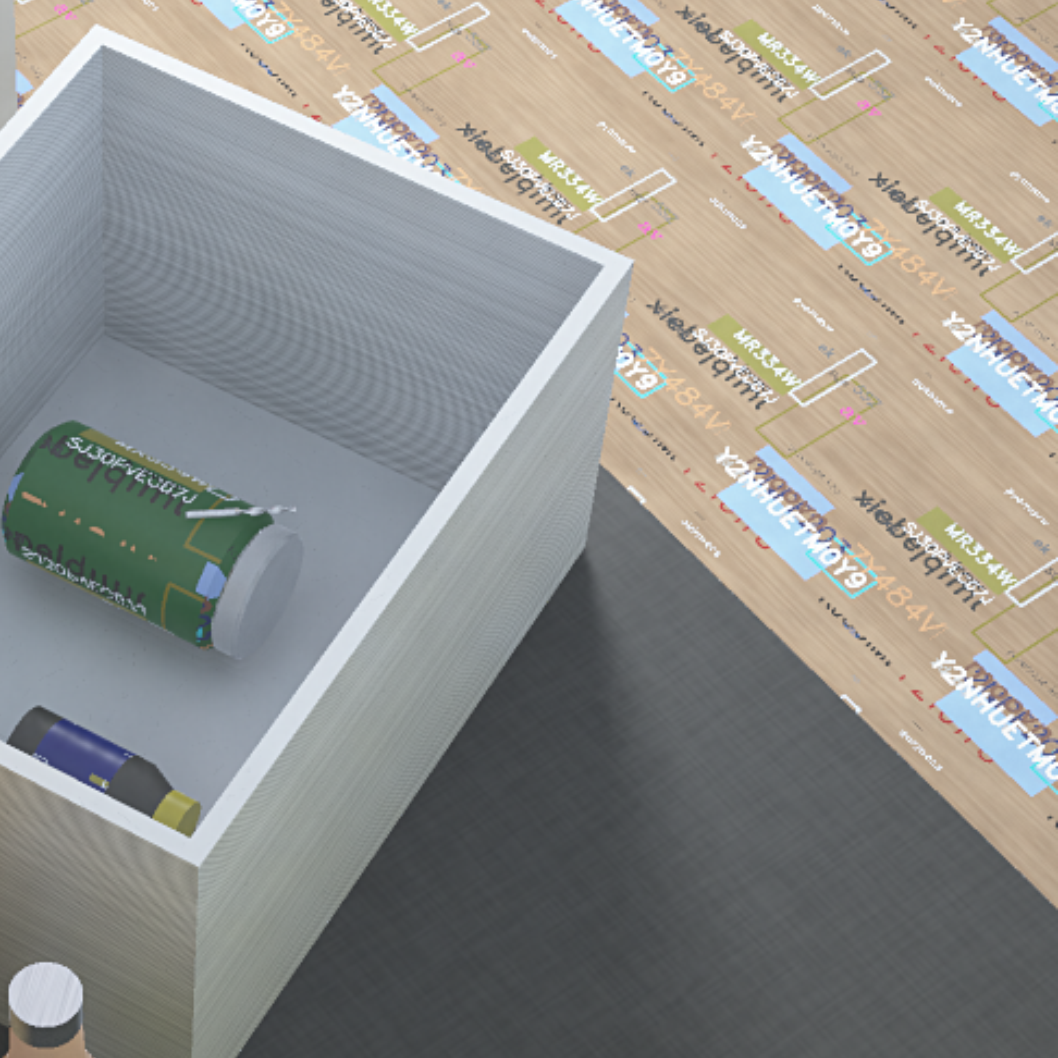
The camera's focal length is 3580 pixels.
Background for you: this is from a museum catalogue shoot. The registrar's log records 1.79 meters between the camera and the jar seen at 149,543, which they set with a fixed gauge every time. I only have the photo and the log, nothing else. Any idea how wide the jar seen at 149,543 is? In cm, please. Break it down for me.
Depth ≈ 179.0 cm (given)
Edge pixels: (117, 606), (184, 472)
Size in the image = √((184 - 117)² + (606 - 472)²) = 150 px
Actual size = depth · size in the image / focal length = 179.0 · 150 / 3580 = 7.5 cm
